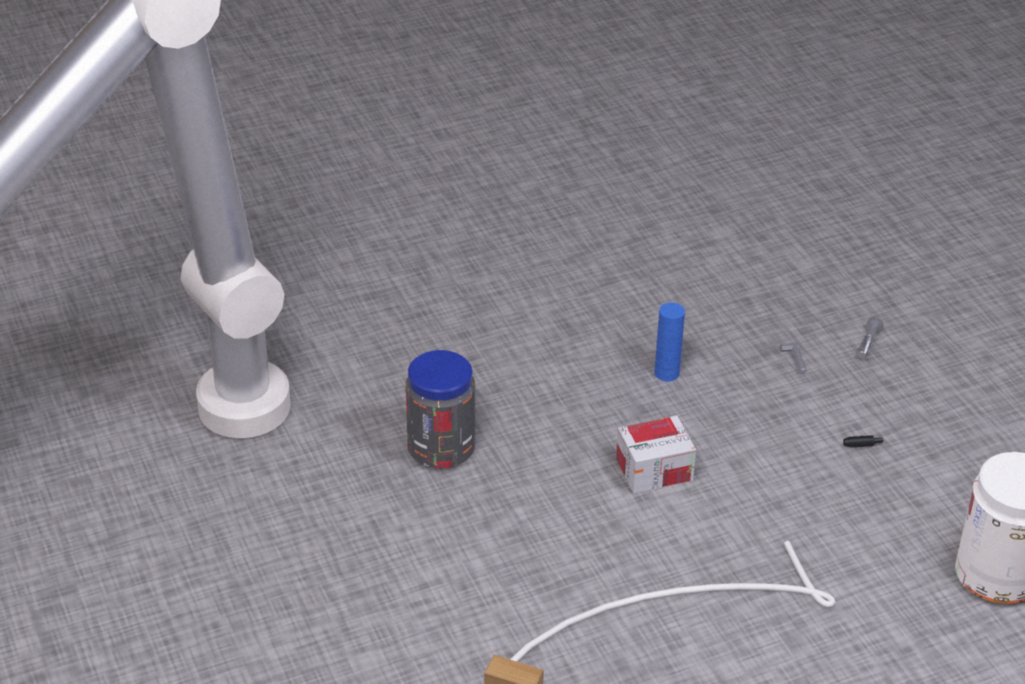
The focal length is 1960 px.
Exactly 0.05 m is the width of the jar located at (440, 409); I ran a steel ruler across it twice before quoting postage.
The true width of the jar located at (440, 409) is 0.05 m.
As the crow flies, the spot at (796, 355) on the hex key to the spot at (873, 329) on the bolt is 0.07 m.
